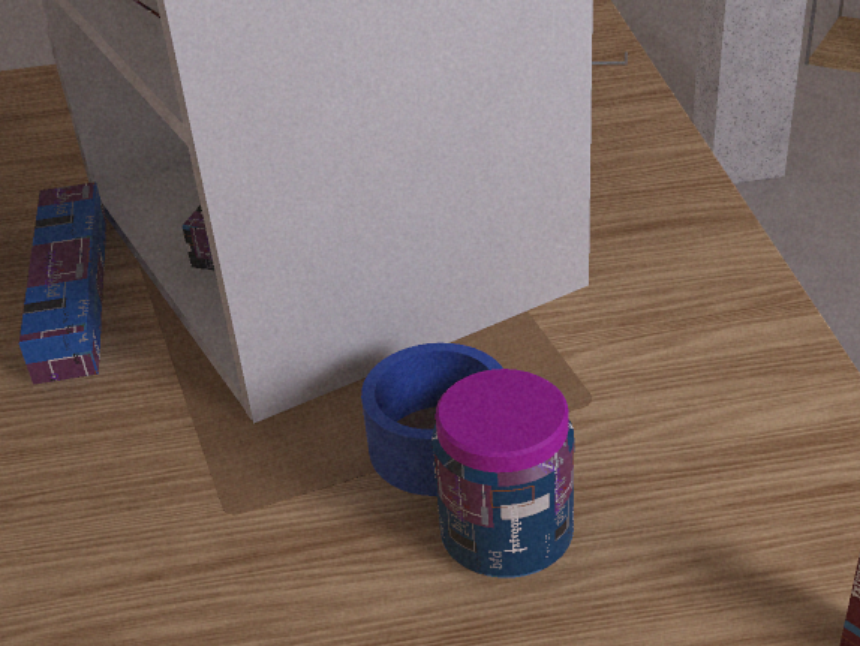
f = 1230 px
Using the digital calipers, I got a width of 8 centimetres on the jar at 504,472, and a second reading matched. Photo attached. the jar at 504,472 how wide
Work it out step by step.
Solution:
True size = 8.0 cm (as stated)
No estimate is needed, so the answer is 8.0 cm.
